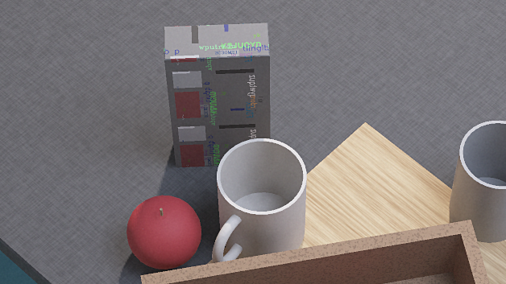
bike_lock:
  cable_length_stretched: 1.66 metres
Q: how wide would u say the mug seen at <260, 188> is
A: 0.08 metres.
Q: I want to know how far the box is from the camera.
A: 1.38 metres.
